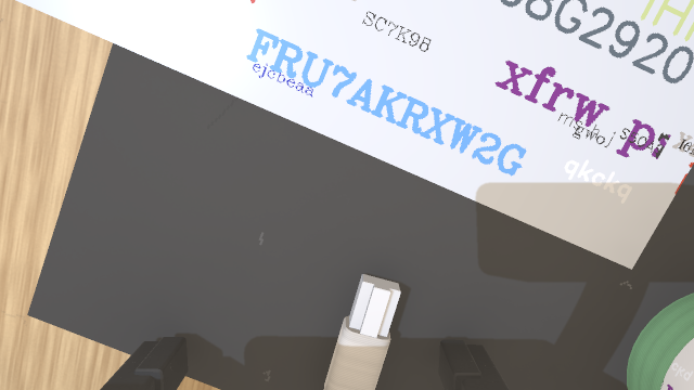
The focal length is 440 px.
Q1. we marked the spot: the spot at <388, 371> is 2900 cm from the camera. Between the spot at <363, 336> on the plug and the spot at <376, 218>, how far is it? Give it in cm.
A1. Approximately 3.5 cm.

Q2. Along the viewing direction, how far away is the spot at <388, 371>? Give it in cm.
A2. I think there's been a mix-up: it looks like 14.2 cm, not 2900 cm.

